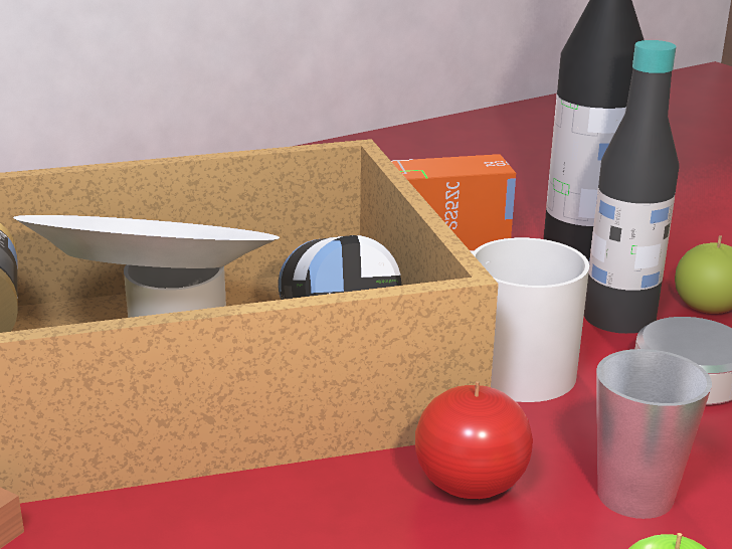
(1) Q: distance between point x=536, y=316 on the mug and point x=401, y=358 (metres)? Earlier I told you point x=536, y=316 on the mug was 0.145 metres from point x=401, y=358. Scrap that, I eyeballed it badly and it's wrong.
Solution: ~0.116 metres.
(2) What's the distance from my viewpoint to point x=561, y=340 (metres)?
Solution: ~0.868 metres.
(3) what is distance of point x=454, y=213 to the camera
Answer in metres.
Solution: ~1.077 metres.
